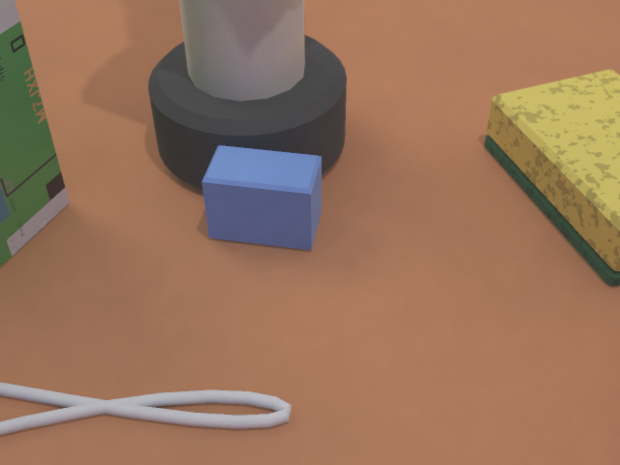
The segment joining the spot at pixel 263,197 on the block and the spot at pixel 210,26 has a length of 2.4 in.
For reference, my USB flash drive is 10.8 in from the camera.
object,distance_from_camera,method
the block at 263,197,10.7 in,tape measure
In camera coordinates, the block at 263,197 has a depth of 10.7 in.
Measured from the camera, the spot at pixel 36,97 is 10.7 in away.
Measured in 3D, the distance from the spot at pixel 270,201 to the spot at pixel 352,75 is 4.7 in.
